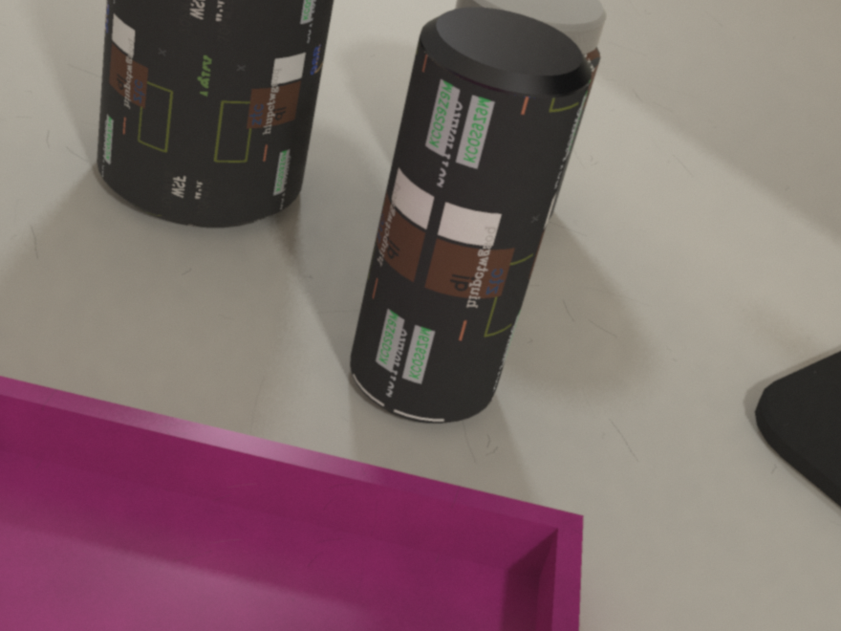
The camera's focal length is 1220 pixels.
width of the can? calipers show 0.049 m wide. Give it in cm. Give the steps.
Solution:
Physical size = 4.9 cm (from the question)
Answer: 4.9 cm
